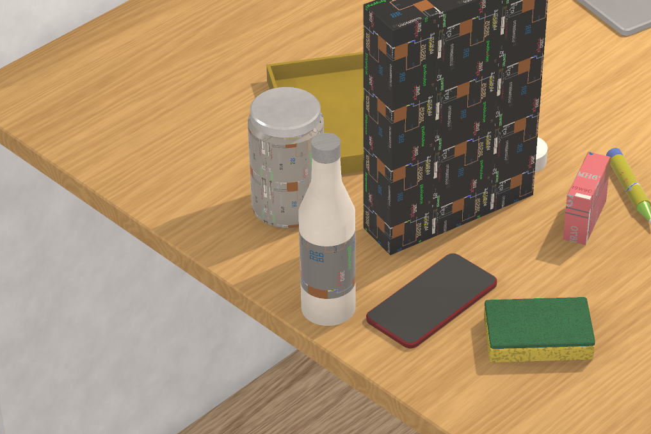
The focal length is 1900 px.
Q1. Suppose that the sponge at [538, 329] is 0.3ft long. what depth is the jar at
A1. 5.6ft.

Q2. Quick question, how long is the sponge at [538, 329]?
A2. 0.3ft.

